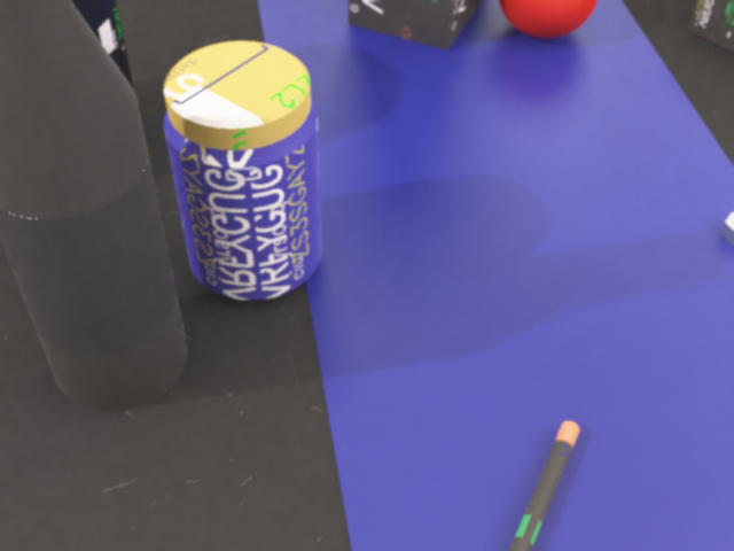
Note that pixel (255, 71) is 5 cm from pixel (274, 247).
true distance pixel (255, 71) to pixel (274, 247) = 5 cm
